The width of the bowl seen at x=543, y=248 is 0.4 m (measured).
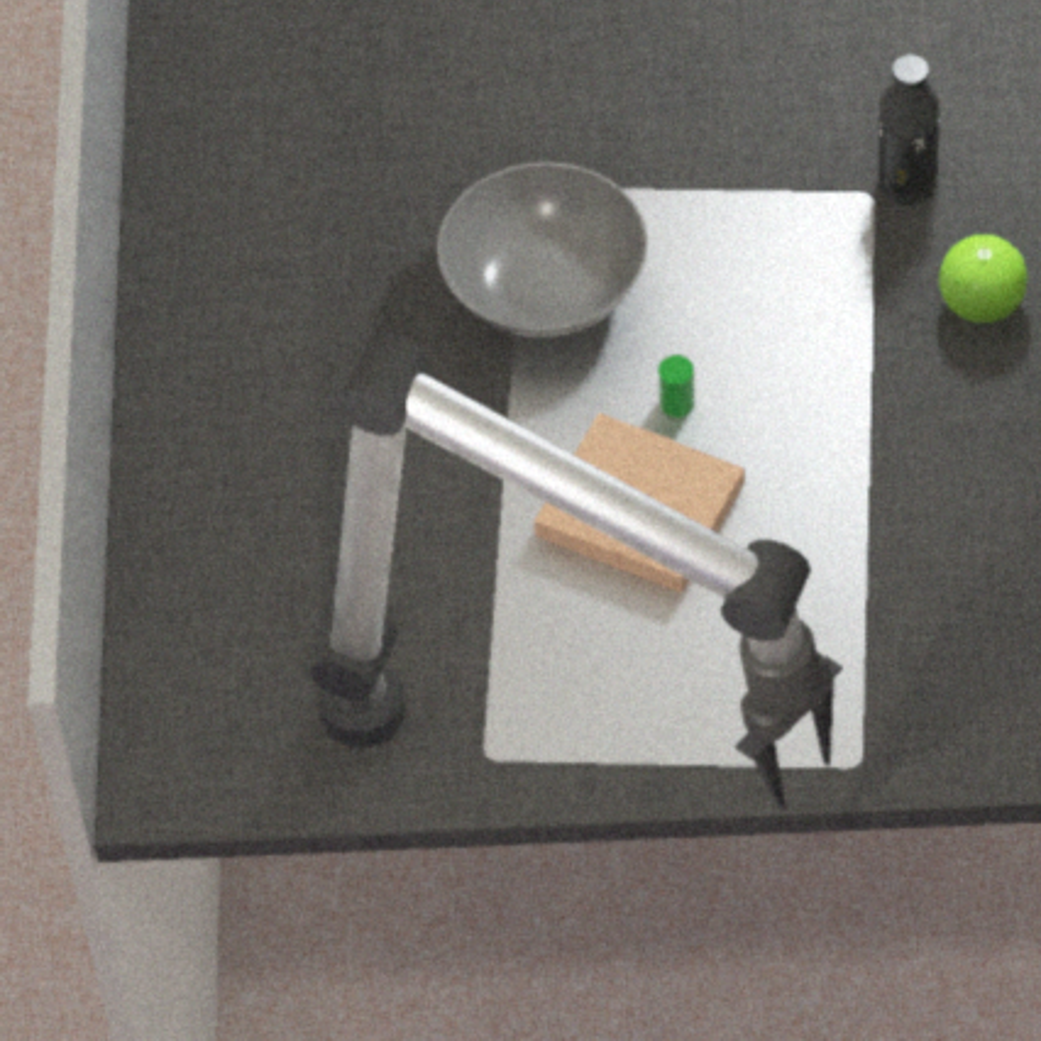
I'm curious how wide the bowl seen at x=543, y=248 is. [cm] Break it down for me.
Real span ≈ 40.0 cm (as stated)
No estimate is needed, so the answer is 40.0 cm.
